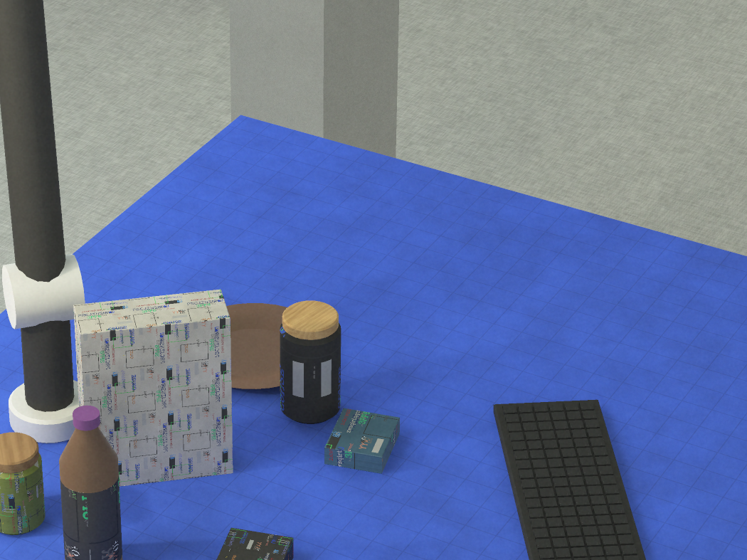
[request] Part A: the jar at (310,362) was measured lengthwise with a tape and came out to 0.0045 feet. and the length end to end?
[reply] I think there's been a mix-up: it looks like 0.5 feet, not 0.0045 feet.
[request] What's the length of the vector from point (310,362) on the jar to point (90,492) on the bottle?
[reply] Close to 1.3 feet.
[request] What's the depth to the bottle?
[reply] Estimated at 9.8 feet.
